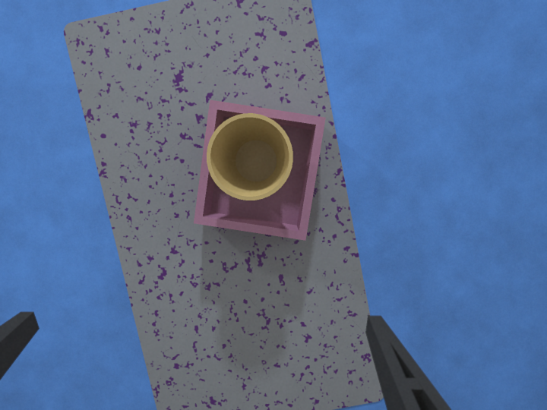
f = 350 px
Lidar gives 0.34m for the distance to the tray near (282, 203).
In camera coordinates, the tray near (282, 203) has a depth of 0.34m.
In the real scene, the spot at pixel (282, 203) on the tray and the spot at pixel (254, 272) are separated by 0.08m, point to point.
